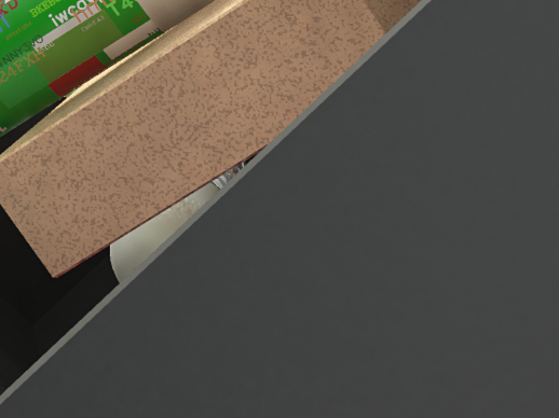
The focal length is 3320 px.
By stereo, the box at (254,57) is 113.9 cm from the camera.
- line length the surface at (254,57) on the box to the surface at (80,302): 43.6 cm
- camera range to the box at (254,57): 113.9 cm
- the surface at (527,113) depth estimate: 84.5 cm
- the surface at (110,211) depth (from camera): 118 cm
